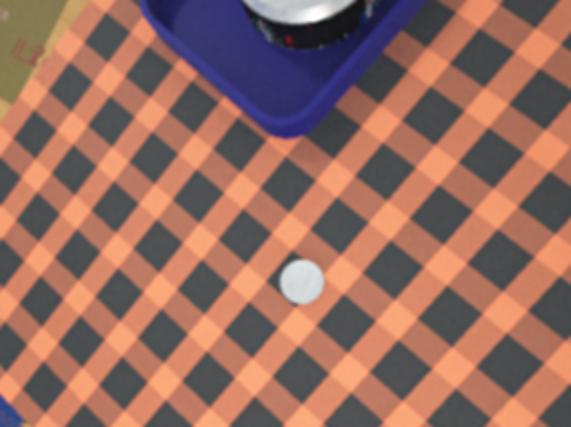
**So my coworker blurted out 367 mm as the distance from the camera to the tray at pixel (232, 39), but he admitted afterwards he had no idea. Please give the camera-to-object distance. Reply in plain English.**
The camera depth at the tray at pixel (232, 39) is 336 mm.

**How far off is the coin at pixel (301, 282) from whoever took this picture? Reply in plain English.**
The coin at pixel (301, 282) is at a depth of 293 mm.

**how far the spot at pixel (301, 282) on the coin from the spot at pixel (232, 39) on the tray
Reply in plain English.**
The vector from the spot at pixel (301, 282) on the coin to the spot at pixel (232, 39) on the tray has a length of 155 mm.

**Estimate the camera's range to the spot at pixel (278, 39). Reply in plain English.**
The spot at pixel (278, 39) has a depth from the camera of 316 mm.

